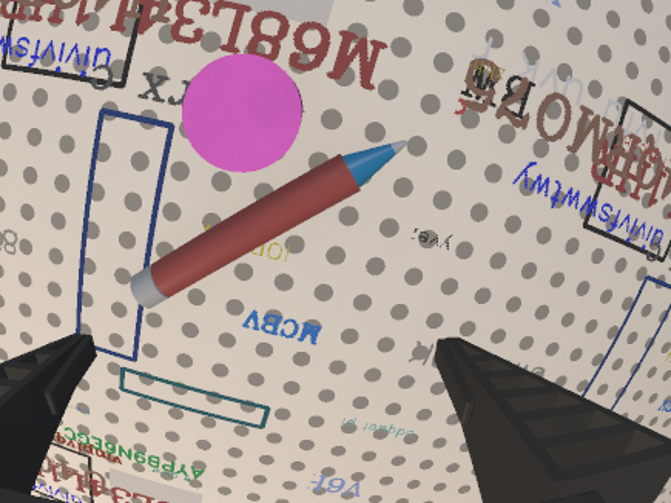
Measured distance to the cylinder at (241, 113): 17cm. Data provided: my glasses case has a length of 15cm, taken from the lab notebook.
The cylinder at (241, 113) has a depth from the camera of 17cm.
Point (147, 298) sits 22cm from the camera.
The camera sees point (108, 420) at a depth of 28cm.
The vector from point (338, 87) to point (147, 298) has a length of 15cm.
